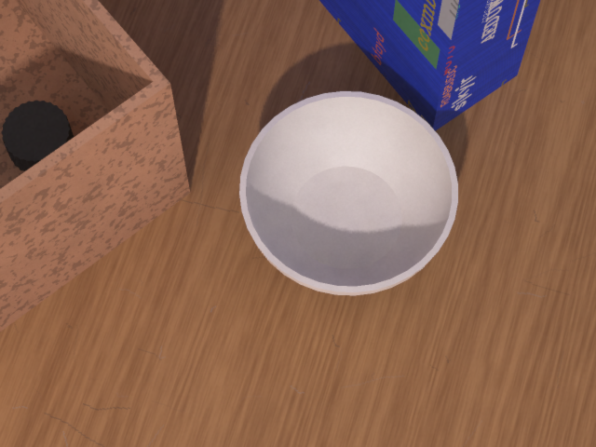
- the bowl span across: 104 millimetres
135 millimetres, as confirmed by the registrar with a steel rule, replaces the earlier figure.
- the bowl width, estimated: 135 millimetres
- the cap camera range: 915 millimetres
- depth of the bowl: 923 millimetres
